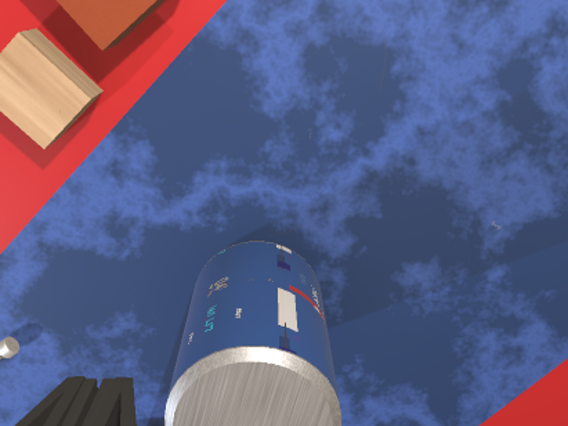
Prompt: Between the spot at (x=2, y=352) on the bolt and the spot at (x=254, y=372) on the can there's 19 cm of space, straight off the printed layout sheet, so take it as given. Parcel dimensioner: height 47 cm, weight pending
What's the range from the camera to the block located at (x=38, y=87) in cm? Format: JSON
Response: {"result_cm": 28.4}

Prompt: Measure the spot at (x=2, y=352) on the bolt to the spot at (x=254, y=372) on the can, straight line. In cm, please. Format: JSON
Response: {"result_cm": 19}

